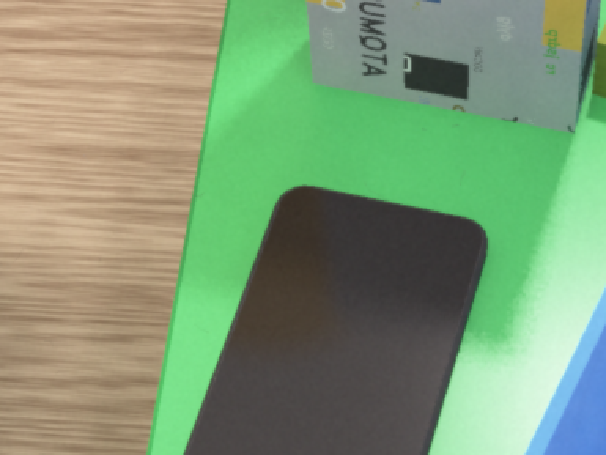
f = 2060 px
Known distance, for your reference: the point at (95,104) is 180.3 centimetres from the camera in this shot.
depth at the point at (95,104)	180.3 centimetres
